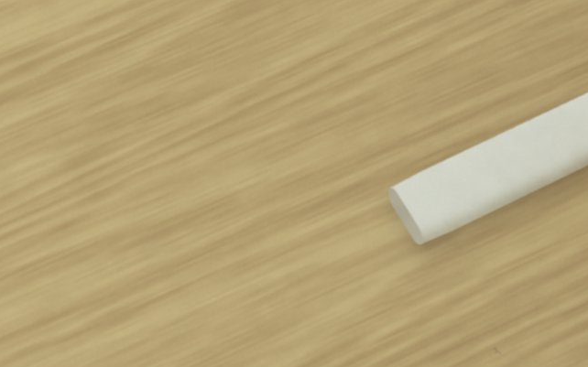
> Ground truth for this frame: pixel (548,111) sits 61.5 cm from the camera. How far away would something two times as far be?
123 cm
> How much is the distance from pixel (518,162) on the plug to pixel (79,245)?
9.2 cm
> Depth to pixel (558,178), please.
60.5 cm
